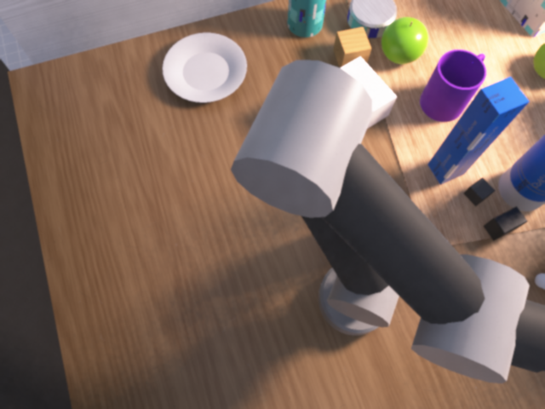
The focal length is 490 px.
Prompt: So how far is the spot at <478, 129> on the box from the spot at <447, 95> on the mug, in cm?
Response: 15 centimeters

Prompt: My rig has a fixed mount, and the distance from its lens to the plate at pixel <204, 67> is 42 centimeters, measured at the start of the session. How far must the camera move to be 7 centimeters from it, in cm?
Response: 35 centimeters

